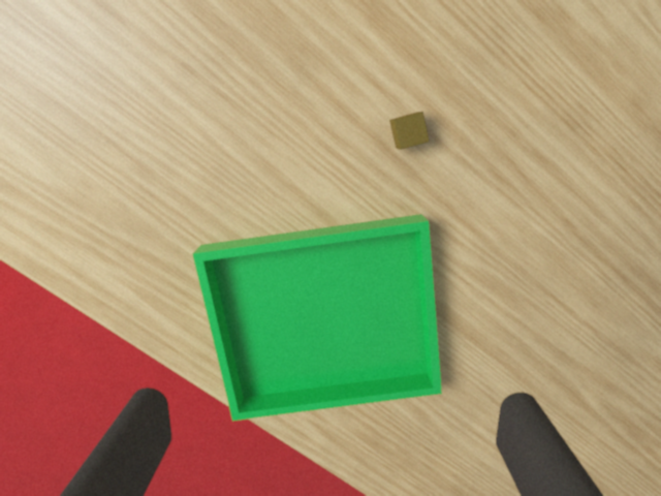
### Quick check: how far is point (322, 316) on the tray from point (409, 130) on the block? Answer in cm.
18 centimetres

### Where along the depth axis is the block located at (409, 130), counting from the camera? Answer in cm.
33.6 centimetres

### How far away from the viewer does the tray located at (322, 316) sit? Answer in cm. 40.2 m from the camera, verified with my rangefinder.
About 40.2 centimetres, going by the photo. Is 40.2 m a typo?

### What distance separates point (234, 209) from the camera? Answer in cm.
37.5 centimetres

